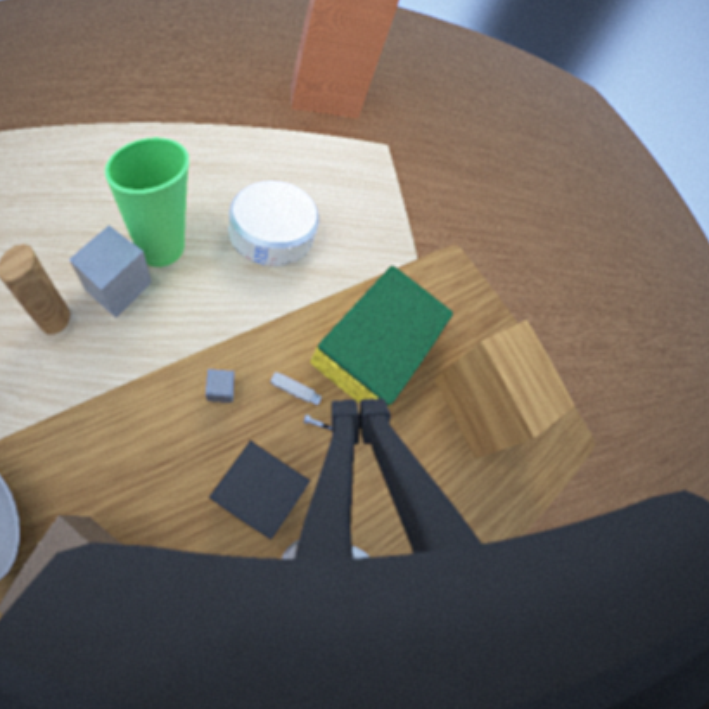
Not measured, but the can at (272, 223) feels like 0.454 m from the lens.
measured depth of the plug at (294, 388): 0.305 m
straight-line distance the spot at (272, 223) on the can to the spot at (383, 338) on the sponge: 0.141 m
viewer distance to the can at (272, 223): 0.326 m
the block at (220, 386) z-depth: 0.273 m
